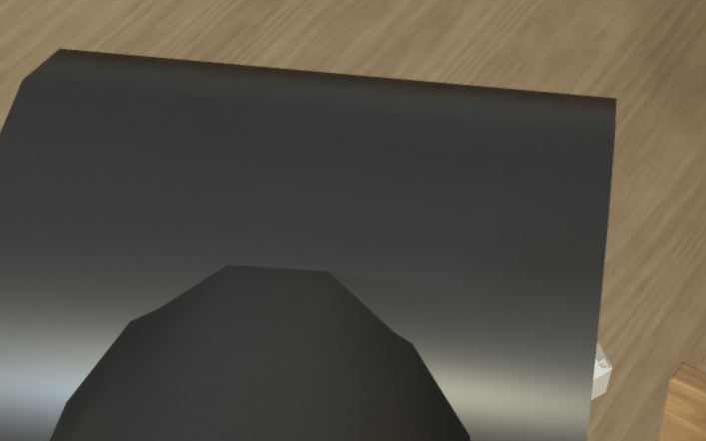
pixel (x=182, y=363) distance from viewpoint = 0.26 meters.
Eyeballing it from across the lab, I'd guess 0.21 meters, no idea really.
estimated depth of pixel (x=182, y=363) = 0.26 meters.
